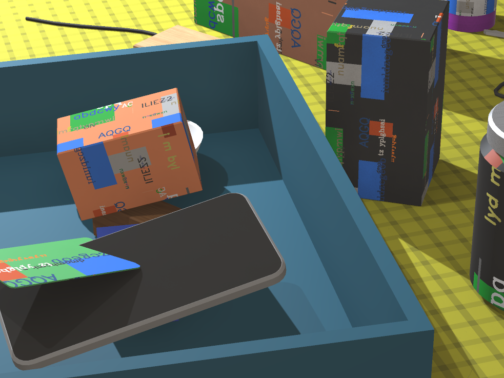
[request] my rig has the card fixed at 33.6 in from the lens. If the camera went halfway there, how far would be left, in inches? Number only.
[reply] 16.8
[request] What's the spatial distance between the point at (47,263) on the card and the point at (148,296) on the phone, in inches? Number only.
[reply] 2.8
